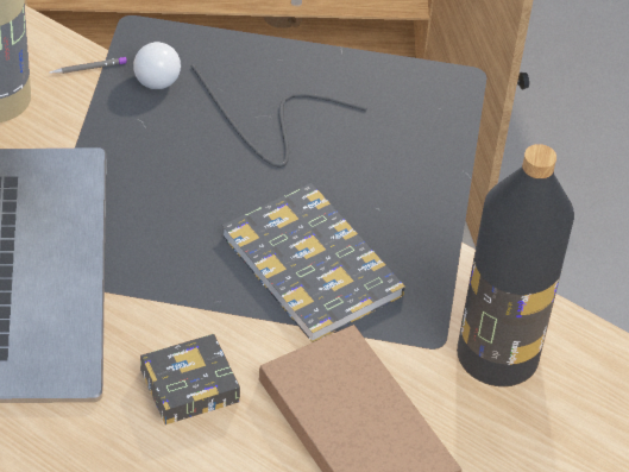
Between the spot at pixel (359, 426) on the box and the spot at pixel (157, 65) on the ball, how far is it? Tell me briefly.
Estimated: 0.54 m.
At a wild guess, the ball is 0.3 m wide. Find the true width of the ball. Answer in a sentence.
It's about 0.06 m across.
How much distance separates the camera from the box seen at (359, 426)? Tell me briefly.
Around 1.93 m.
